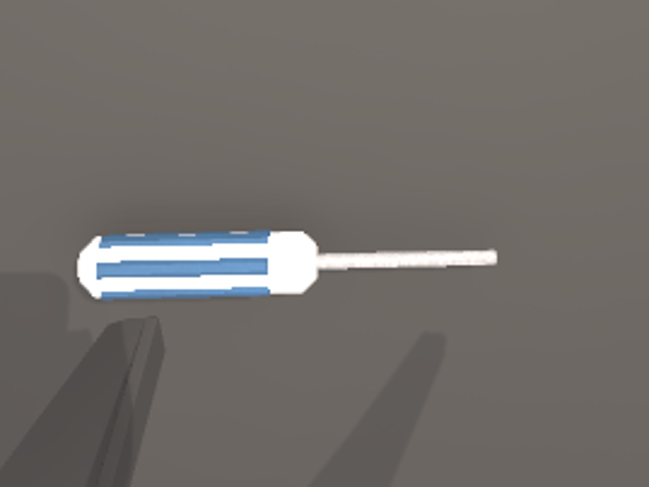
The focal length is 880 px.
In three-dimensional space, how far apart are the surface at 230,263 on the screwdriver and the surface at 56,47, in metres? 0.057
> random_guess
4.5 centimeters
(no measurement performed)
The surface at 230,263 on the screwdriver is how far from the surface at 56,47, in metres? 0.057
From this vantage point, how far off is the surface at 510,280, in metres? 0.212
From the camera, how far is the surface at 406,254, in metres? 0.197
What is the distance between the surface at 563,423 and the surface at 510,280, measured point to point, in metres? 0.06
